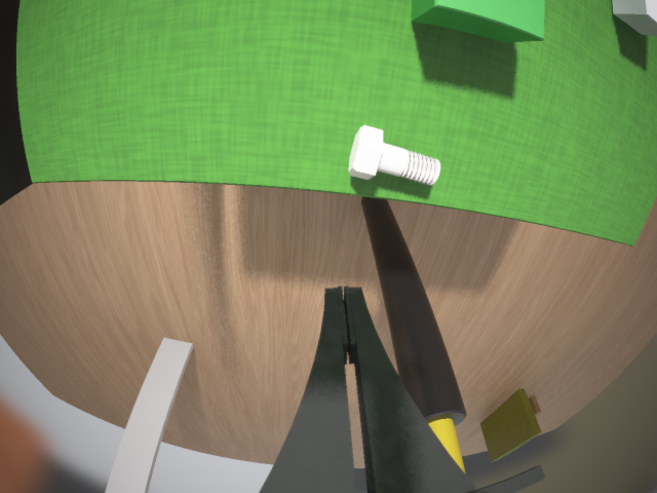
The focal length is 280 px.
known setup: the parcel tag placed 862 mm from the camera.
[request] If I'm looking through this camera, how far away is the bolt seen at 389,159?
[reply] The depth is 139 mm.
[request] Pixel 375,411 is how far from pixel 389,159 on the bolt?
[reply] My estimate is 115 mm.
